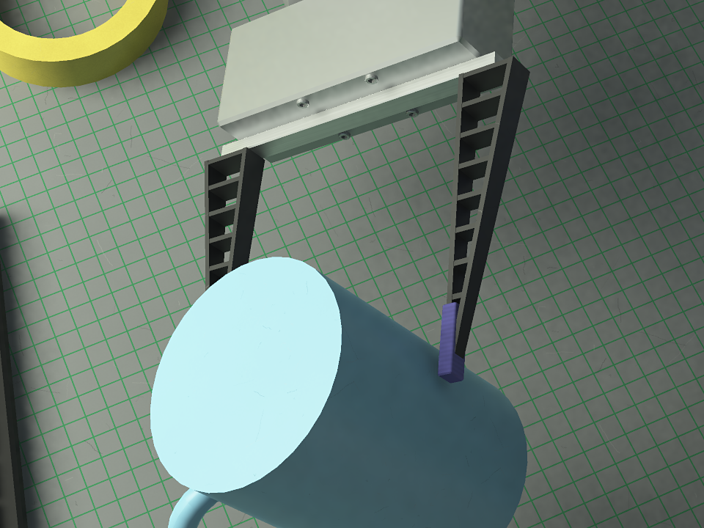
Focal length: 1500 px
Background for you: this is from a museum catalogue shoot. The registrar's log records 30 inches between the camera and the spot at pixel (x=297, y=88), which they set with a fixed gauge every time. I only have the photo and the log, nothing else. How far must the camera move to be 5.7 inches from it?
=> 24.3 inches
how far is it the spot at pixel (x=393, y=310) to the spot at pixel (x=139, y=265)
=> 6 inches
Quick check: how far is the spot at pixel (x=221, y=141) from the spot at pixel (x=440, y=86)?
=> 9.2 inches
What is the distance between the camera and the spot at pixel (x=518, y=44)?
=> 37.5 inches
